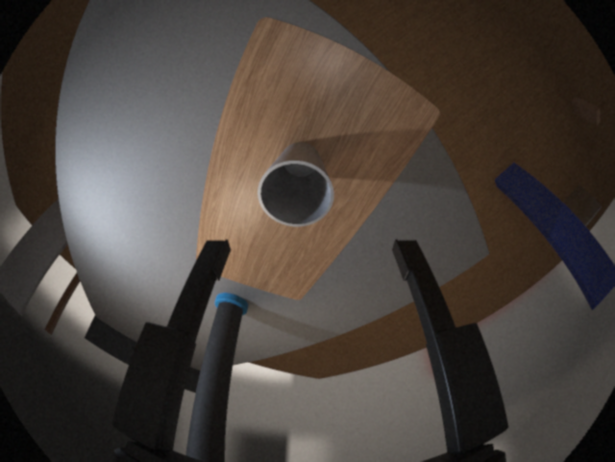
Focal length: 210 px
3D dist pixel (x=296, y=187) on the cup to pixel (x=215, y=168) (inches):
5
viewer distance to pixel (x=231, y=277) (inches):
18
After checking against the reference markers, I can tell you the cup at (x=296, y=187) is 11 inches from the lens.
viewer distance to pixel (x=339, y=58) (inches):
8
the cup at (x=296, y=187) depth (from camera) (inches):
11
